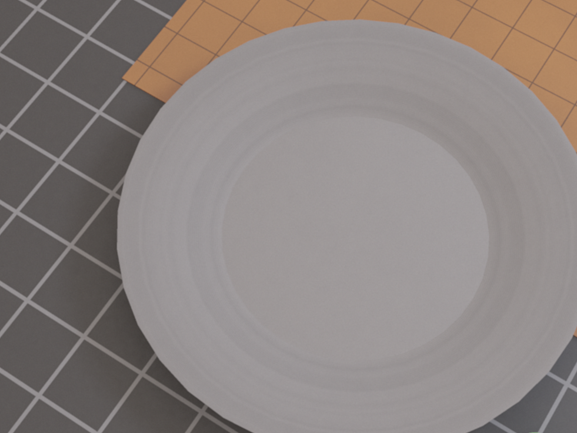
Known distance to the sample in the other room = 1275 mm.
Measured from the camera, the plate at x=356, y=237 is 570 mm away.
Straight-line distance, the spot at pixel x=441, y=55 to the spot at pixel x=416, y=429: 207 mm.
